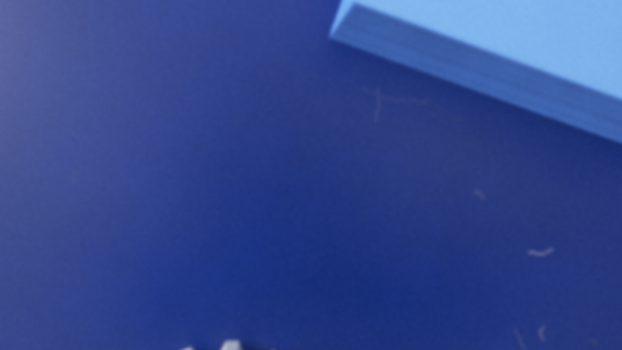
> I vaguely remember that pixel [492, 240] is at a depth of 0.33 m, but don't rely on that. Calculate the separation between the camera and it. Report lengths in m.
about 0.151 m
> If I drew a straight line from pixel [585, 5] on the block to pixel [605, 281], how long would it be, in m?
about 0.072 m
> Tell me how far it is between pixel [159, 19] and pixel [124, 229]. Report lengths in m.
about 0.048 m
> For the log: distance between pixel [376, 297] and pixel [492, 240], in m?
about 0.029 m
